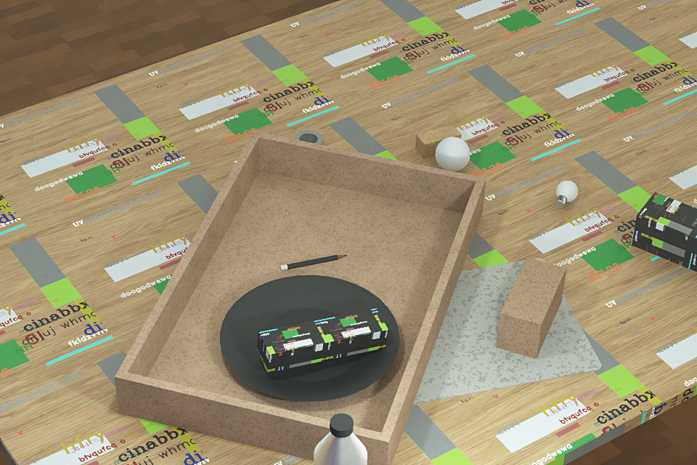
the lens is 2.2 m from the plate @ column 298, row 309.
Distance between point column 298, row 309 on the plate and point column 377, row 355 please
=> 0.14 m
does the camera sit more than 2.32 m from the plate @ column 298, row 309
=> No
